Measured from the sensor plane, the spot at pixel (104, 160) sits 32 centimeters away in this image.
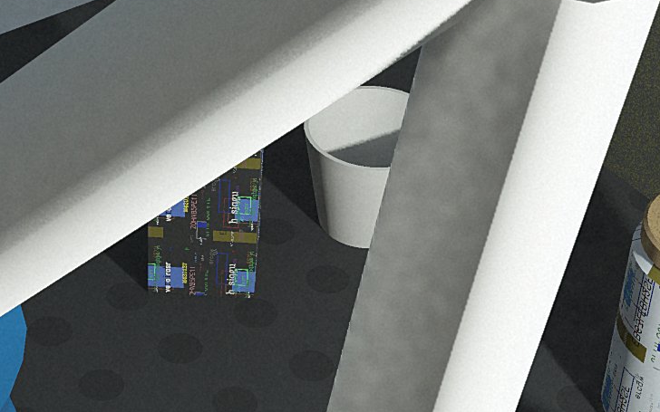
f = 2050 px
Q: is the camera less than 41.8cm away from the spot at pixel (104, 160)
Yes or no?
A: yes
